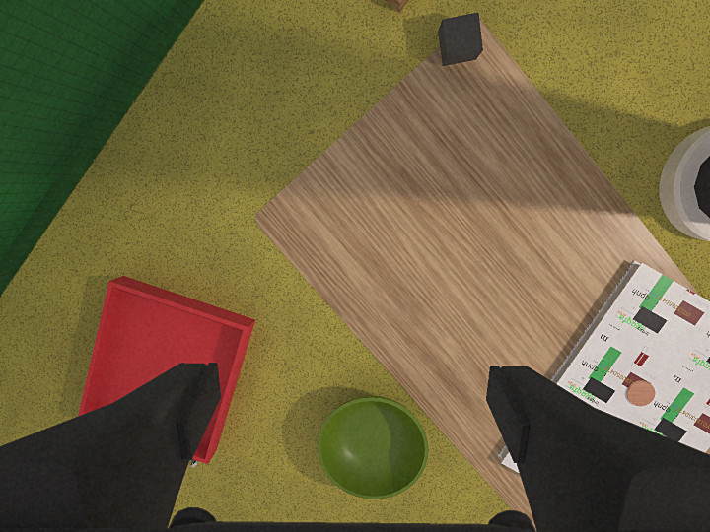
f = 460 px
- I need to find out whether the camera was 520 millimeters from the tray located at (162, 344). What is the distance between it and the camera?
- The tray located at (162, 344) is at a depth of 404 millimeters.
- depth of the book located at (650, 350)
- In camera coordinates, the book located at (650, 350) has a depth of 370 millimeters.
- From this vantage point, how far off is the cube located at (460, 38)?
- The cube located at (460, 38) is at a depth of 325 millimeters.
